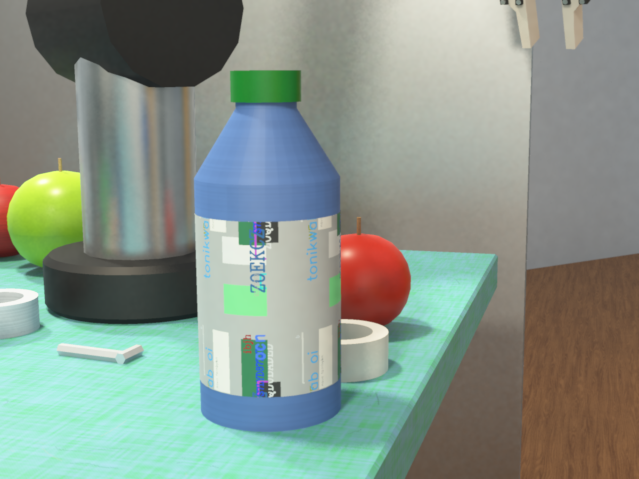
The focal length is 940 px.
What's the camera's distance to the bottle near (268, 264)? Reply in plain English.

Measured from the camera, the bottle near (268, 264) is 37.7 centimeters away.

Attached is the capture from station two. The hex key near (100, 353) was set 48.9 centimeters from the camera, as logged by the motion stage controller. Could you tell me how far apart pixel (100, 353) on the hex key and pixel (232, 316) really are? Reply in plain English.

Taking depth into account, pixel (100, 353) on the hex key and pixel (232, 316) are 13.4 centimeters apart.

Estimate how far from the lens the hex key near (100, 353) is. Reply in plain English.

The distance from the camera to the hex key near (100, 353) is 48.9 centimeters.

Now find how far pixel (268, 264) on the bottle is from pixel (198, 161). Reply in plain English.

As the crow flies, pixel (268, 264) on the bottle to pixel (198, 161) is 68.9 centimeters.

